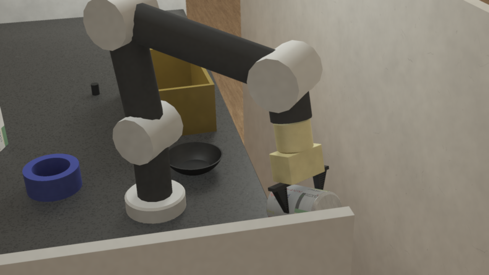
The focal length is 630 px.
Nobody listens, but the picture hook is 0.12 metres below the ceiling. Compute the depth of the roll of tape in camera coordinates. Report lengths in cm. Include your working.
Actual size ≈ 10.7 cm
Edge pixels: (25, 183), (80, 172)
Size in pixels = √((80 − 25)² + (183 − 172)²) = 56 px
Depth = focal length × actual size / size in pixels = 630 × 10.7 / 56 = 120.4 cm
